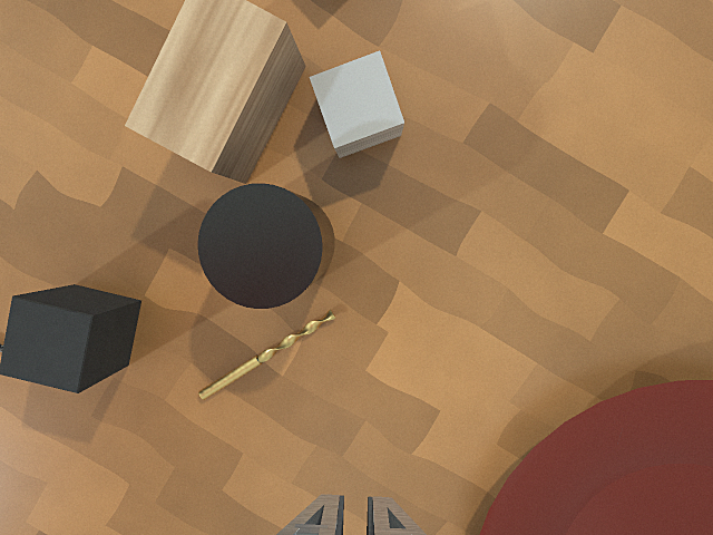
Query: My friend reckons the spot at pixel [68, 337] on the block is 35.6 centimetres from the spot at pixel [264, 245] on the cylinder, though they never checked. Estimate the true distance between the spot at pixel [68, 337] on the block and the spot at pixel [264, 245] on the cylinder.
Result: About 7.7 centimetres
